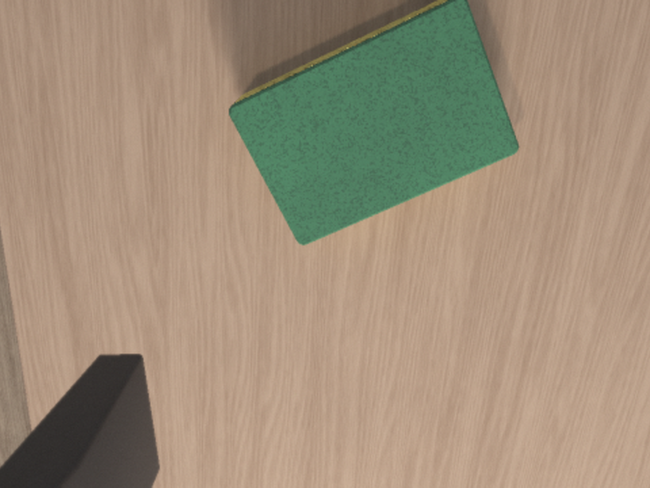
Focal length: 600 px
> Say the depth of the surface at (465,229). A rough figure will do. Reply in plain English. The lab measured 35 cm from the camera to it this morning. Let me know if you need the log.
35 cm, going by the figure you gave.
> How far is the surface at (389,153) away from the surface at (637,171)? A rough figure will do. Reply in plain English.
Straight line: 15 cm.
